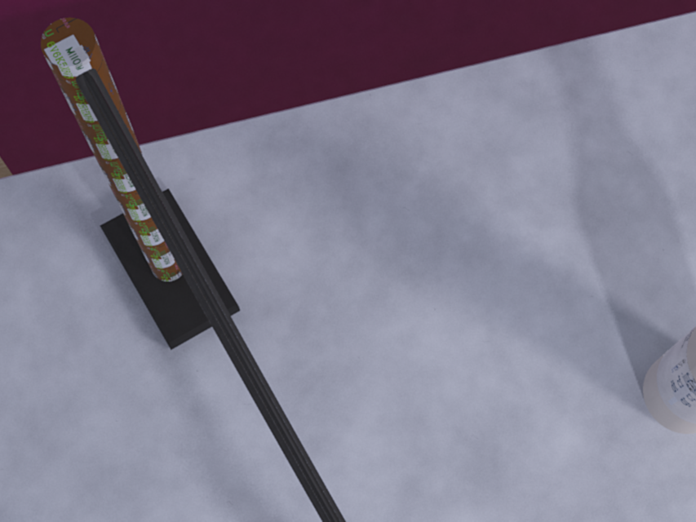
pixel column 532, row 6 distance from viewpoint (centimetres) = 146.1
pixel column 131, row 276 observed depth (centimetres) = 88
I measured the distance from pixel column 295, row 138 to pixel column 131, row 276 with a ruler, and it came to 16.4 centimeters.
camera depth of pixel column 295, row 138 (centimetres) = 92.4
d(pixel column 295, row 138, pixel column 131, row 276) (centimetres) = 16.4
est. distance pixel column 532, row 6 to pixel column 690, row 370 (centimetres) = 79.3
